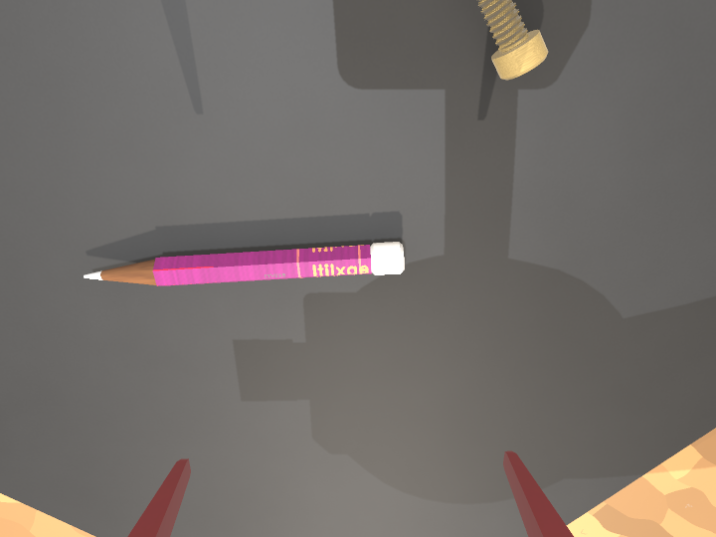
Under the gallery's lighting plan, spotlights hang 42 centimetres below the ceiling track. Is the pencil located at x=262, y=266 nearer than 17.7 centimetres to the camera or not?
yes
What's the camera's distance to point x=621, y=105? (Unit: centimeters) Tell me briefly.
Looks like 13.6 centimetres.
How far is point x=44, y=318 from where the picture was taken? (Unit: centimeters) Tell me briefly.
I'd estimate 16.5 centimetres.
